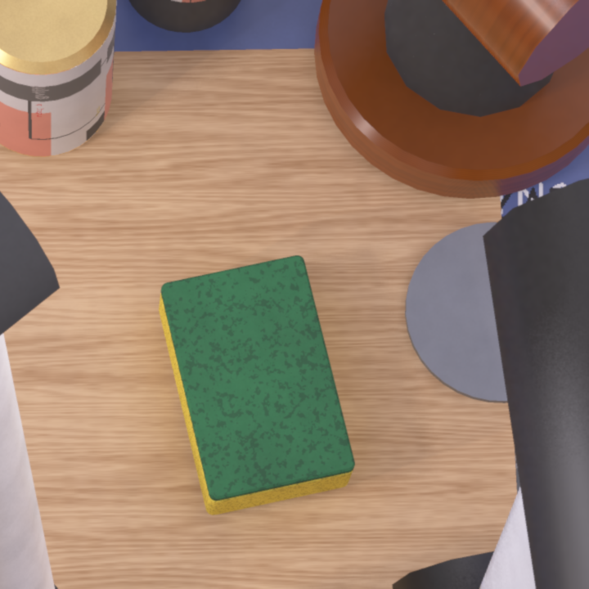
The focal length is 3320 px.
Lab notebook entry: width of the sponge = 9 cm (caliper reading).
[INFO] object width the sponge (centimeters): 9
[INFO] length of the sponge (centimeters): 14
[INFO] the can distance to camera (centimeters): 187
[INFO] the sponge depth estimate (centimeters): 193
